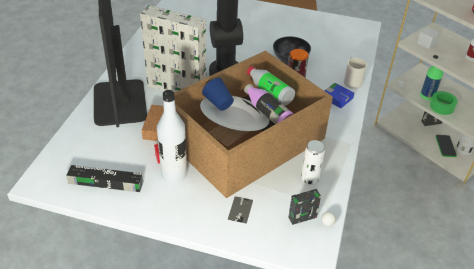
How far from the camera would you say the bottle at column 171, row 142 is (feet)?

4.8 feet

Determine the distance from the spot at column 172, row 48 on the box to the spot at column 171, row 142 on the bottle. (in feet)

1.3 feet

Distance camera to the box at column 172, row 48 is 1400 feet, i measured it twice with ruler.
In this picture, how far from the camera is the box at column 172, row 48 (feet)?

It looks closer to 5.8 feet, so I'd double-check that 1400 feet.

